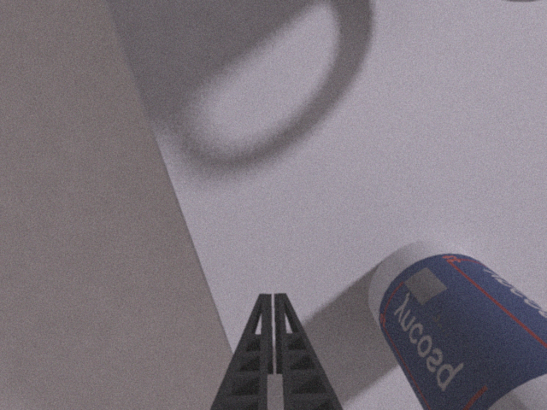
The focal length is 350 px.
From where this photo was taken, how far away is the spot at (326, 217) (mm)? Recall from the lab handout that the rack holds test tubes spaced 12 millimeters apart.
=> 155 millimeters
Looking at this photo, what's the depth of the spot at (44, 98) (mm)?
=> 872 millimeters
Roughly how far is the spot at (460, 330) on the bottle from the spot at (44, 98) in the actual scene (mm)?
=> 1029 millimeters
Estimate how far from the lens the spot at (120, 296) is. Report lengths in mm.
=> 1053 millimeters
